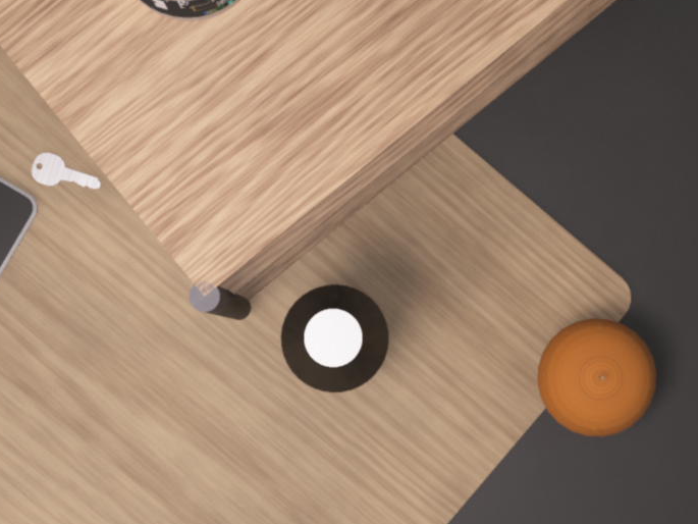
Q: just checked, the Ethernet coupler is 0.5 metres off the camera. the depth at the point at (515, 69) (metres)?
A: 1.78
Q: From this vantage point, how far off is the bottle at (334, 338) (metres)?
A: 1.55
